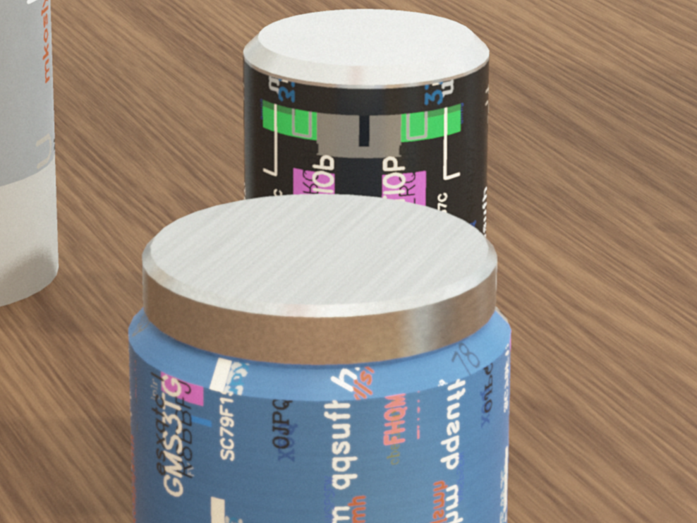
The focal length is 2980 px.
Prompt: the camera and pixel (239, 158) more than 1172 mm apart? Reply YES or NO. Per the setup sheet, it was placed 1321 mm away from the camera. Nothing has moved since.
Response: YES.

